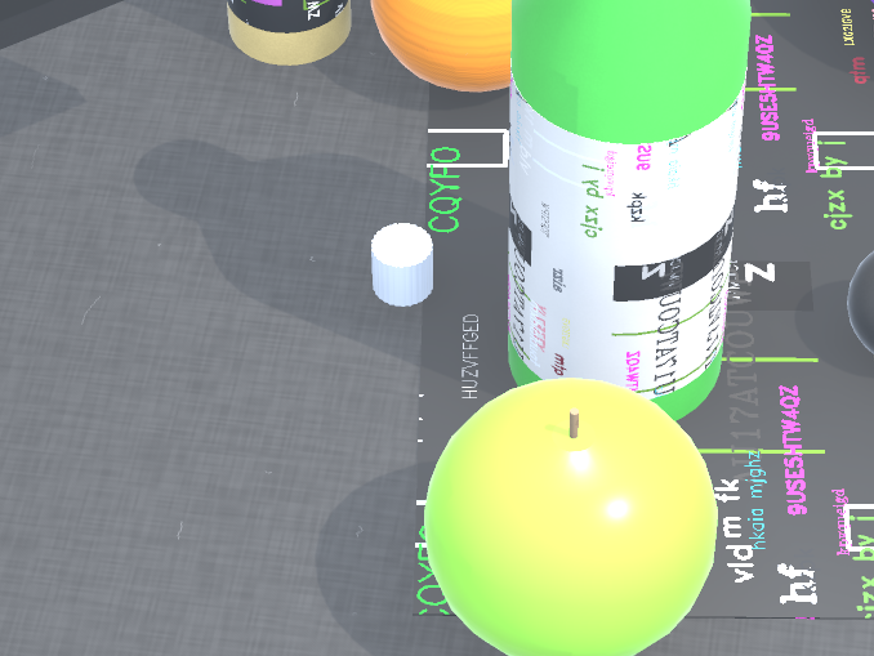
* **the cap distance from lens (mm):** 999
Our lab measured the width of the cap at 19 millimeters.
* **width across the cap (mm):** 19
